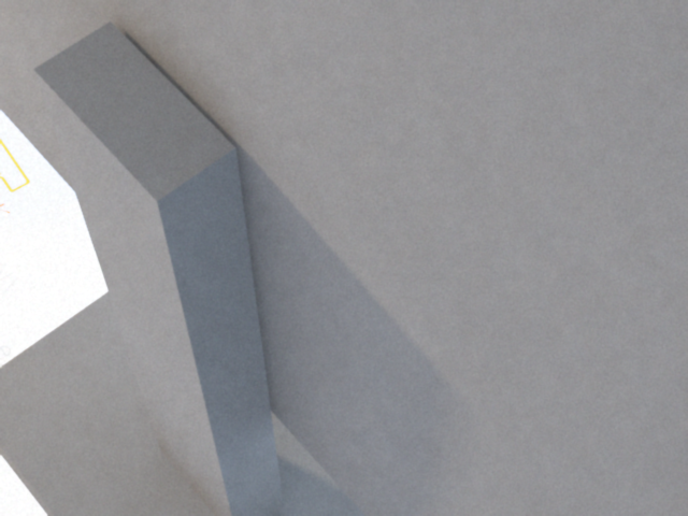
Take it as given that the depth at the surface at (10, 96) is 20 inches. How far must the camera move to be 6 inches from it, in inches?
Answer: Going by the figure you gave, it's 14 inches.
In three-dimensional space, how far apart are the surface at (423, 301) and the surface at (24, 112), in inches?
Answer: It comes to 10.4 inches.
